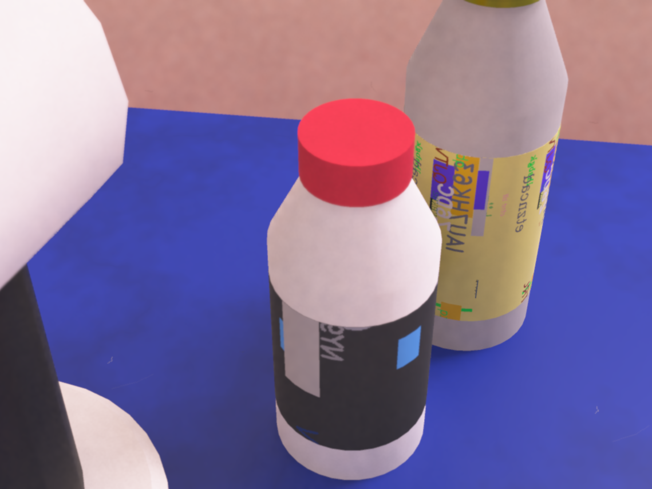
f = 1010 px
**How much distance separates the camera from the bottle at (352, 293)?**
approximately 26.2 cm

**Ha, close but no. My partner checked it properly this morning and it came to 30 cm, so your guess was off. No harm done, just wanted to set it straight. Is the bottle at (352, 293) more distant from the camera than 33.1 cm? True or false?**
false

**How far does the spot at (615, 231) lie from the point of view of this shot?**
approximately 46.3 cm

